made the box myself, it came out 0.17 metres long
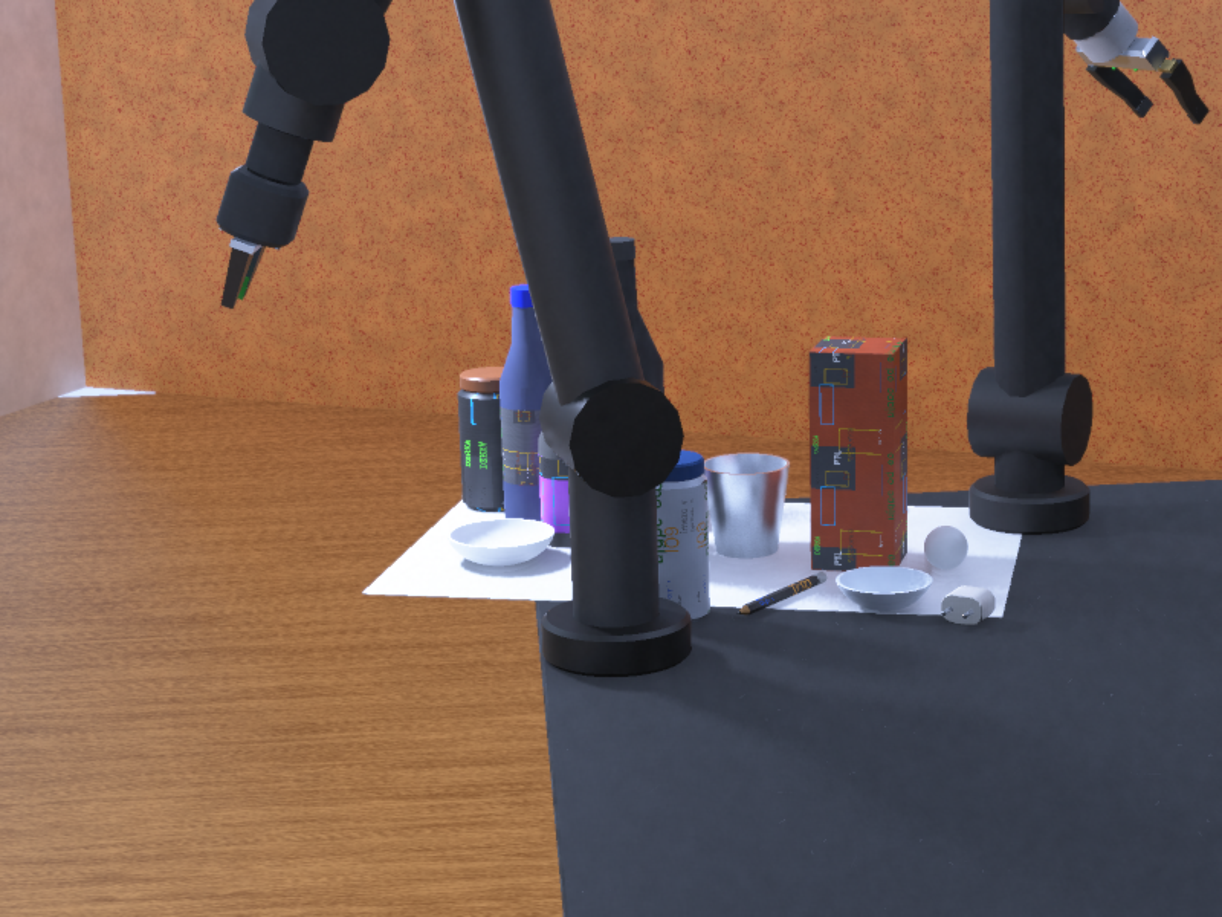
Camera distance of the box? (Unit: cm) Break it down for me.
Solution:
Actual size = 17.0 cm (as stated)
Opposite edges: (857, 338), (857, 567)
Size in the image = 567 − 338 = 229 px
Focal length ≈ 2510 px
Distance from the camera = focal length × actual size / size in the image = 2510 × 17.0 / 229 = 186.3 cm
